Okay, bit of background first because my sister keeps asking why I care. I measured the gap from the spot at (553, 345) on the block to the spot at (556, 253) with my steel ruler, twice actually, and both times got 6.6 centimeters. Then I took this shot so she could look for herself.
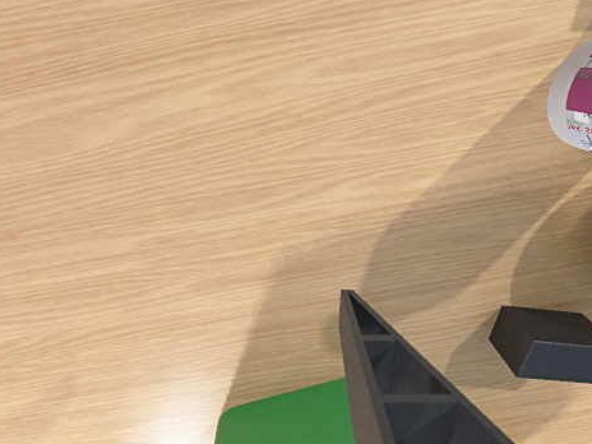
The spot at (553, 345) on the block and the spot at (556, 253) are 6.6 centimeters apart.
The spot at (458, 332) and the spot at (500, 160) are 13.8 centimeters apart.
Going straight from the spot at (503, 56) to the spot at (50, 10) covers 25.8 centimeters.
